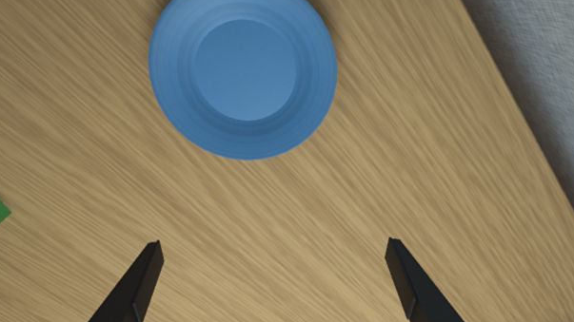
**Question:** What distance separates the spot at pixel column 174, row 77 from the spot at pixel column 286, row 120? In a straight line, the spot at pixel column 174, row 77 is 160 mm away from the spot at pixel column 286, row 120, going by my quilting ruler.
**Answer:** 160 mm.

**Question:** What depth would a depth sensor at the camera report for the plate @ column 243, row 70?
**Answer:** About 466 mm.

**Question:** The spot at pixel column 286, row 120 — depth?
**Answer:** About 492 mm.

